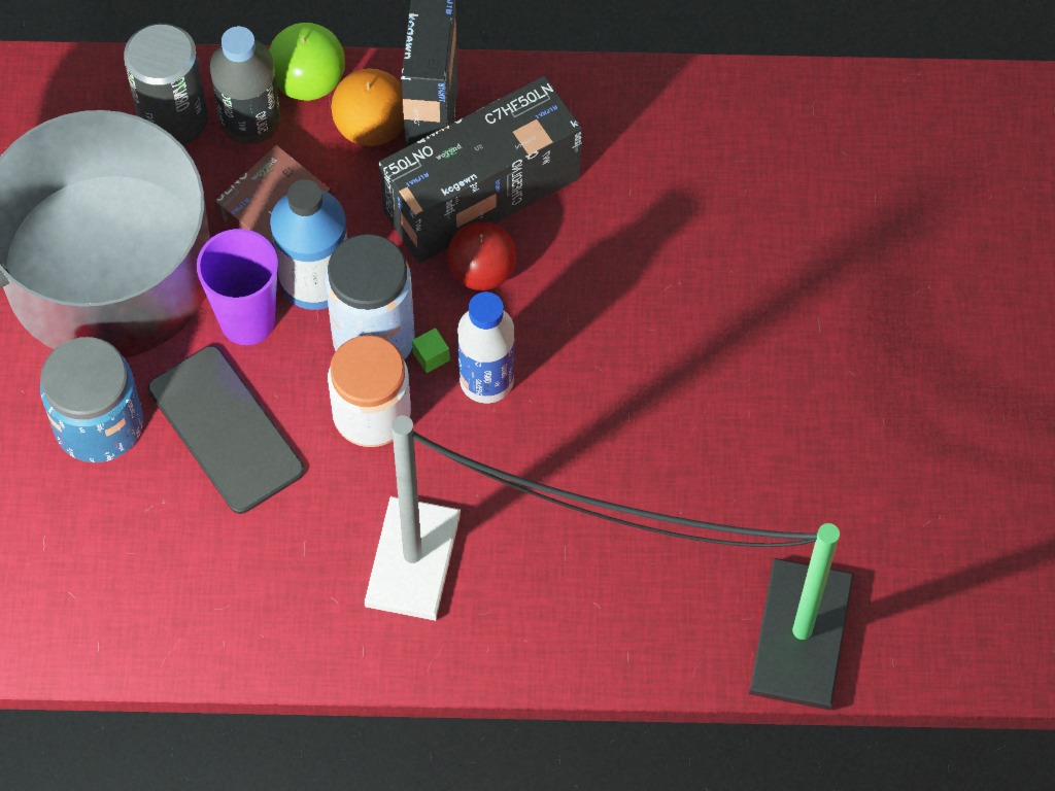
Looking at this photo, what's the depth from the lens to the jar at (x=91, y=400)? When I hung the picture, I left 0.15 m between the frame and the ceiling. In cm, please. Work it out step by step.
True size ~ 7.9 cm
Edge pixels: (48, 414), (134, 385)
Size in the image = sqrt((134 - 48)**2 + (414 - 385)**2) = 91 px
Focal length ~ 2850 px
Depth = focal length * true size / size in the image = 2850 * 7.9 / 91 = 247.4 cm
